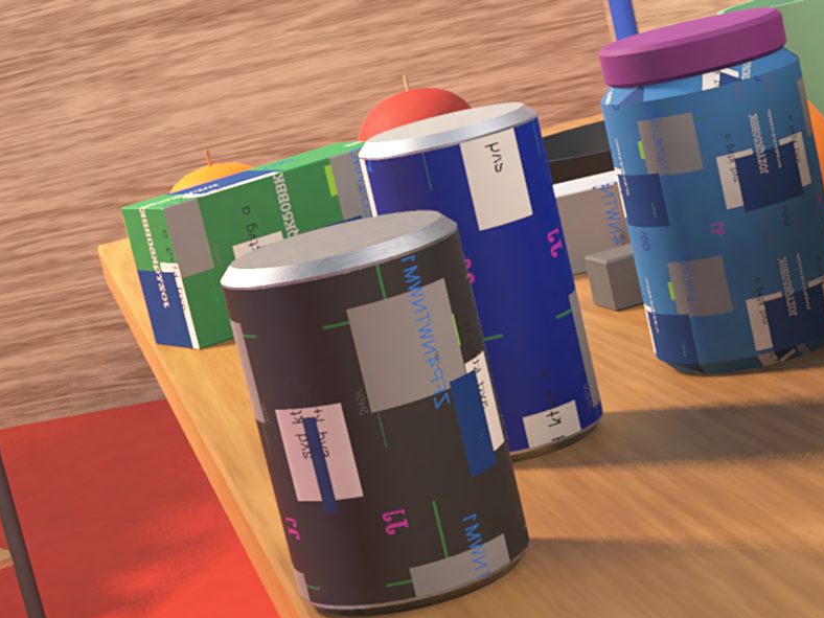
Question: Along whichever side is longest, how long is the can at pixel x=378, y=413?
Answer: 122 millimeters.

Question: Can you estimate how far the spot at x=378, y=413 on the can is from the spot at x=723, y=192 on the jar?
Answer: 247 millimeters.

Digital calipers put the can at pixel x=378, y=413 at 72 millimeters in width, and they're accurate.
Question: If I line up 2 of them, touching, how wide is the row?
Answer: 144 millimeters.

